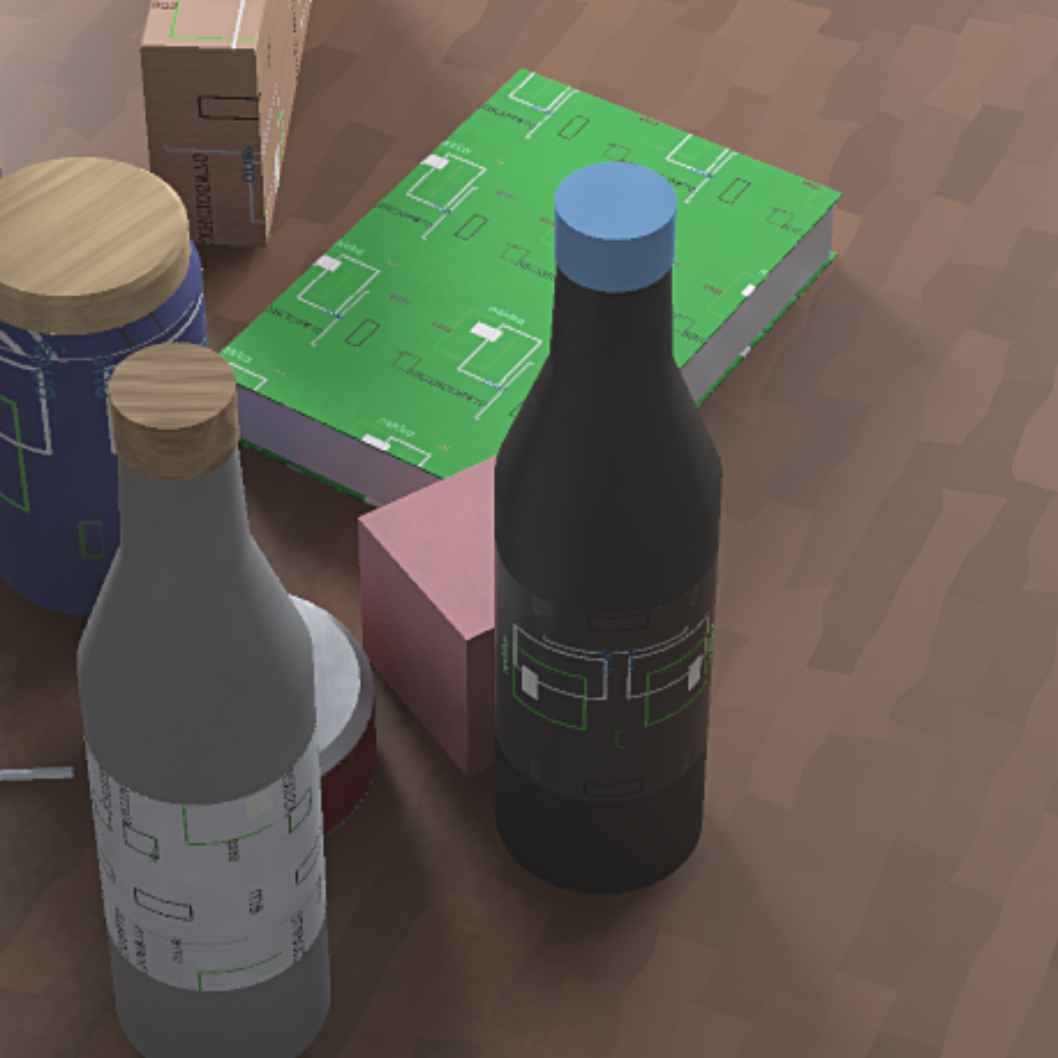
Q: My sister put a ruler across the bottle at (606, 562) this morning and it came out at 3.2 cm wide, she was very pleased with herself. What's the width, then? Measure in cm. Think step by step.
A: Physical size: about 3.2 cm (given)
So the width is 3.2 cm.
